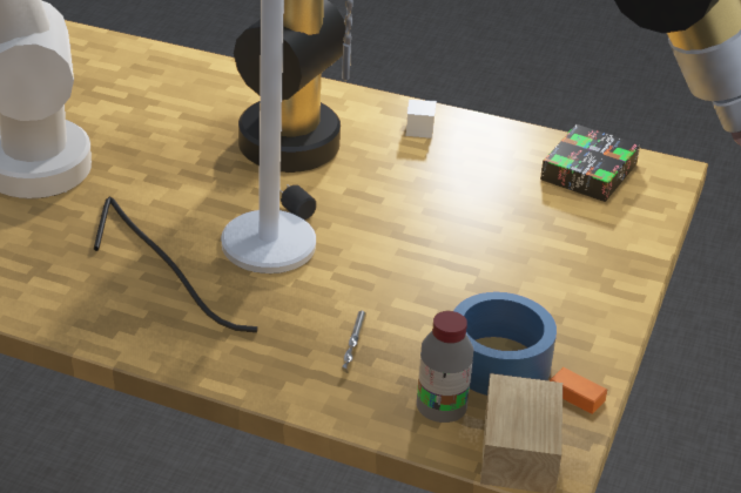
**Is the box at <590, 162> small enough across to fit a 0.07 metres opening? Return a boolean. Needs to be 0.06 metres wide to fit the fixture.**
false

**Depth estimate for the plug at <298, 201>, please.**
1.68 metres

